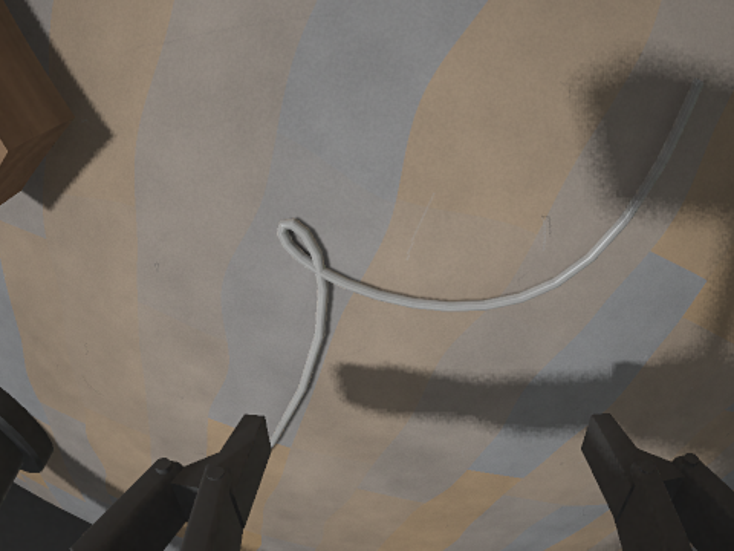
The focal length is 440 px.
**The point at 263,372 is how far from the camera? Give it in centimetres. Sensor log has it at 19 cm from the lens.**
19 cm

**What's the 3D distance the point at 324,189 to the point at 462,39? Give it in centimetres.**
6.3 cm

